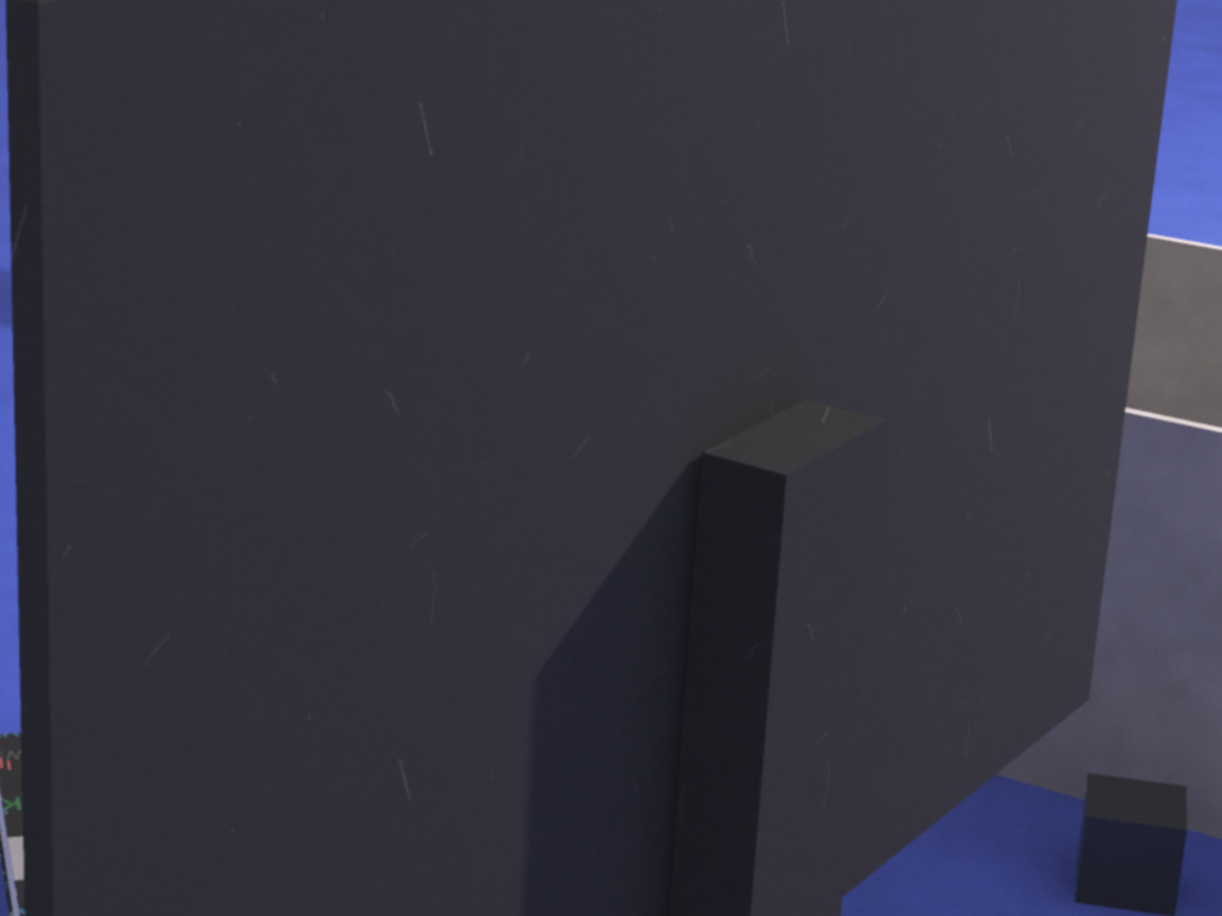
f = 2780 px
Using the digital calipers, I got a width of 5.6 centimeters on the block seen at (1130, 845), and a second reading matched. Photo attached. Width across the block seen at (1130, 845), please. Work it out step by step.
Physical size = 5.6 cm (as stated)
So the width is 5.6 cm.
